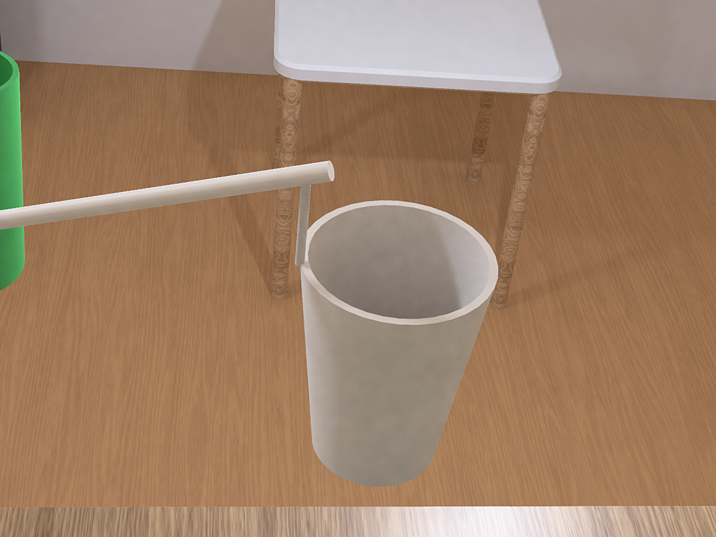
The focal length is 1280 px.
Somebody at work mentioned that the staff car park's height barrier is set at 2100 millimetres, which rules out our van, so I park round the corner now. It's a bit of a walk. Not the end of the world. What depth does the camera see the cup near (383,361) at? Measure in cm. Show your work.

Actual span: about 6.2 cm
Edges: (303, 312), (464, 370)
Span in the image = sqrt((464 - 303)^2 + (370 - 312)^2) = 171 px
Distance = focal length * actual span / span in the image = 1280 * 6.2 / 171 = 46.4 cm
